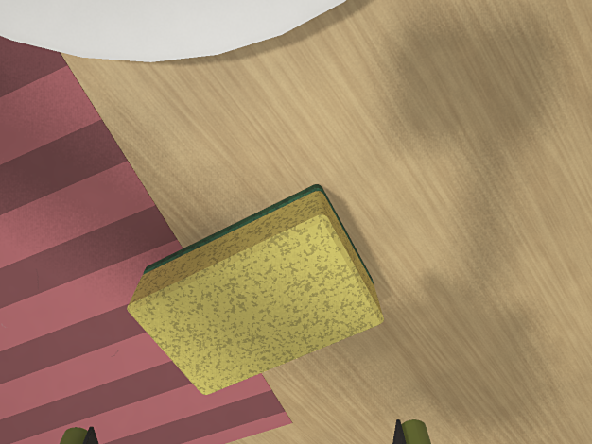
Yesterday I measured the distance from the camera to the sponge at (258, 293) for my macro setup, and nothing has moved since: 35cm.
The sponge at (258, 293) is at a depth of 35cm.
